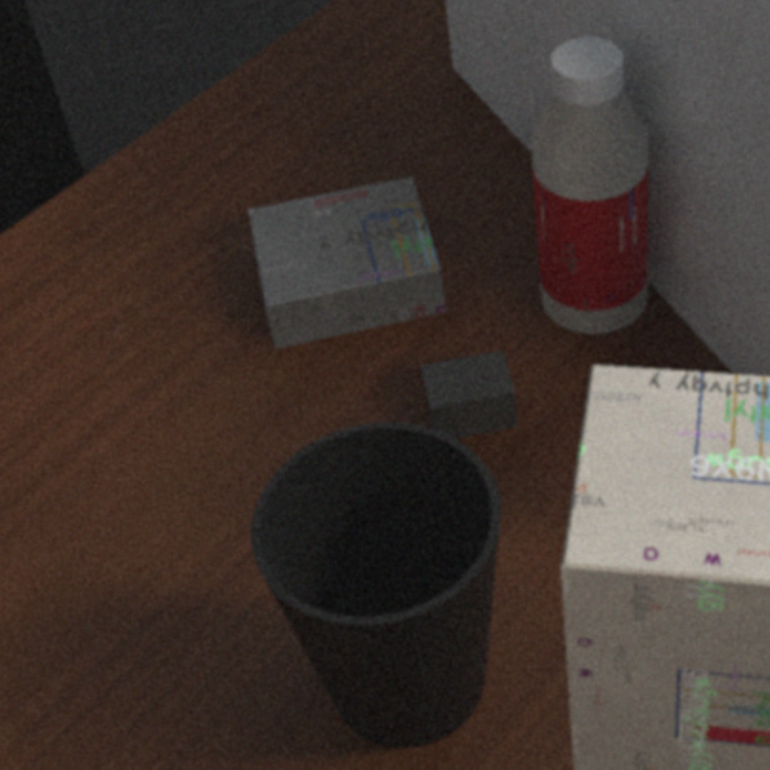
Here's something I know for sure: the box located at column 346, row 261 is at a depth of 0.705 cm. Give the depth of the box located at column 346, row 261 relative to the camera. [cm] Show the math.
0.705 cm can't be right, so I'll go by the picture.
True size ≈ 8.2 cm
Opposite edges: (261, 279), (433, 243)
Size in pixels = √((433 − 261)² + (279 − 243)²) = 176 px
Focal length ≈ 1500 px
Distance = focal length × true size / size in pixels = 1500 × 8.2 / 176 = 69.9 cm
